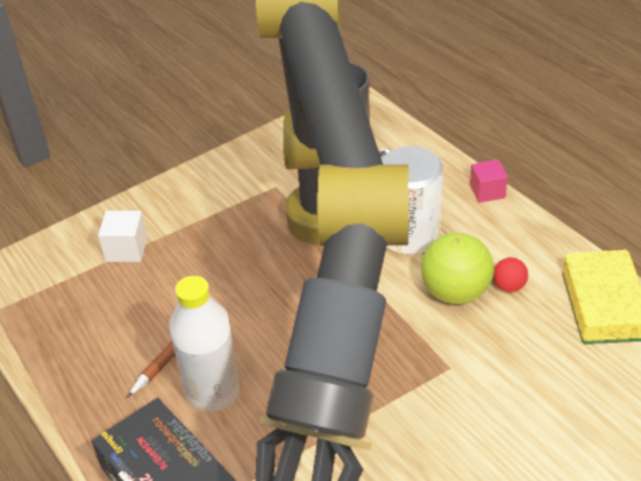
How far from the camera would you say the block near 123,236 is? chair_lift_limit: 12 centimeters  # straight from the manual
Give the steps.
Real size ≈ 5.6 cm
Opposite edges: (100, 236), (146, 236)
Apparent size = 146 - 100 = 46 px
Focal length ≈ 970 px
Distance from the camera = focal length × real size / apparent size = 970 × 5.6 / 46 = 118.1 cm
